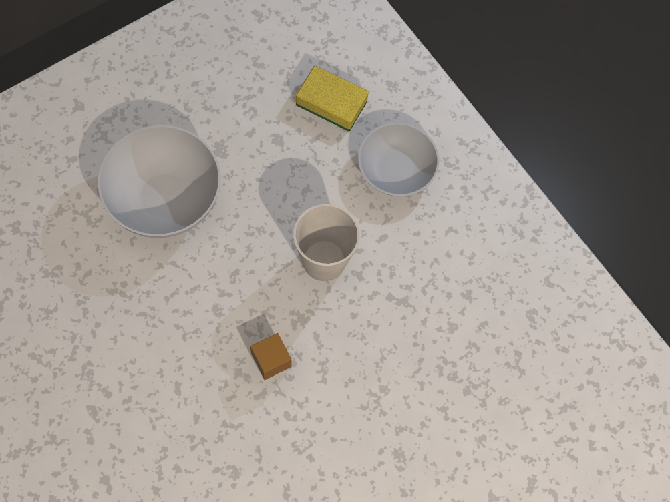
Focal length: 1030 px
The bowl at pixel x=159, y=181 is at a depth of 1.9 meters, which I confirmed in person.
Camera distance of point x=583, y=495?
1.7 meters

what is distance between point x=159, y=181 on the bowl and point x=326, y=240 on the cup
0.3 meters

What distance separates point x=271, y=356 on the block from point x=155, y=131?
0.5 meters

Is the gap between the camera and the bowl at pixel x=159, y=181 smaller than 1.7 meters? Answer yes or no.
no

